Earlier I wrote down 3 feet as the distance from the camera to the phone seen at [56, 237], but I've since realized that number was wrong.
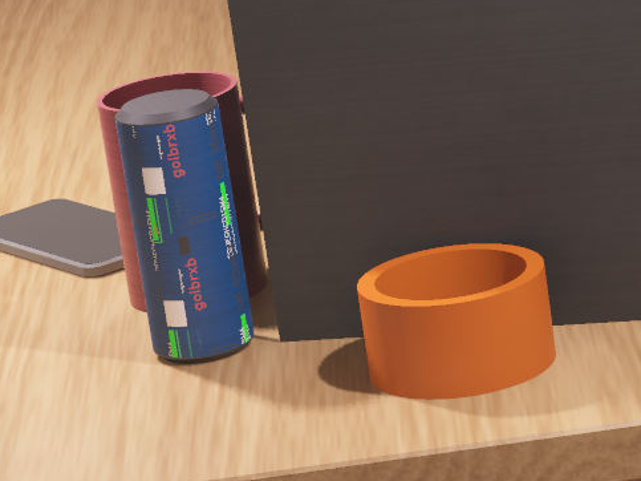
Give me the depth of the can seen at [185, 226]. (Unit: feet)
5.7 feet
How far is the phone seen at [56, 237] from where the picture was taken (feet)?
6.5 feet
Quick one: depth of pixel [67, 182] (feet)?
7 feet
